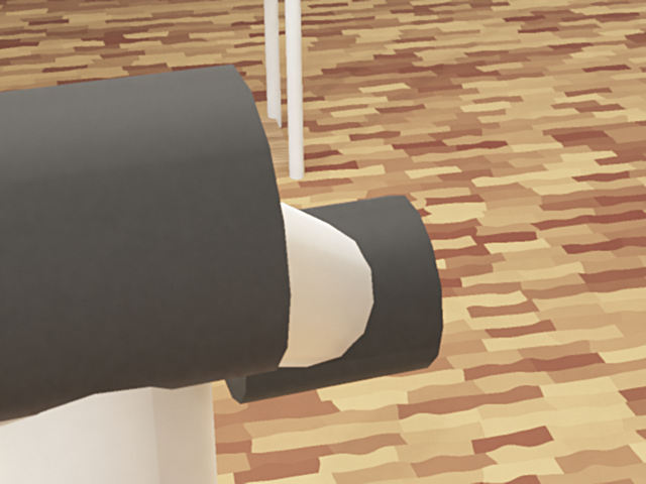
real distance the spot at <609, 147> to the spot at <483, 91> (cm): 25
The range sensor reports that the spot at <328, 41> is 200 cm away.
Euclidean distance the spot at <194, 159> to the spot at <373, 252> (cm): 27.4
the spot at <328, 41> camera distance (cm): 200
